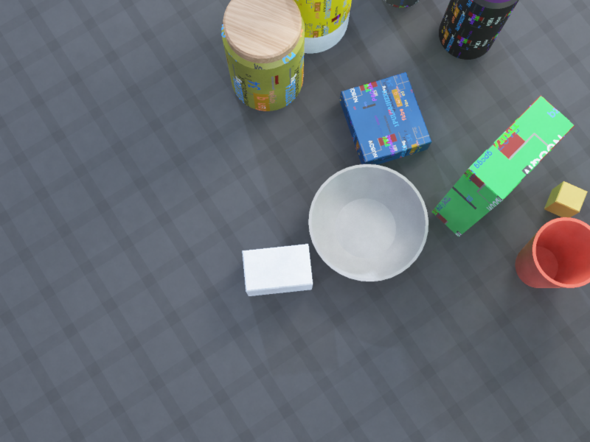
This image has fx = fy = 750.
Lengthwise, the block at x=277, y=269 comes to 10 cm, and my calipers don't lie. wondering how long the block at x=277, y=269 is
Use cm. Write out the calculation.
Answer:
Real size ≈ 10.0 cm (from the question)
So the length is 10.0 cm.
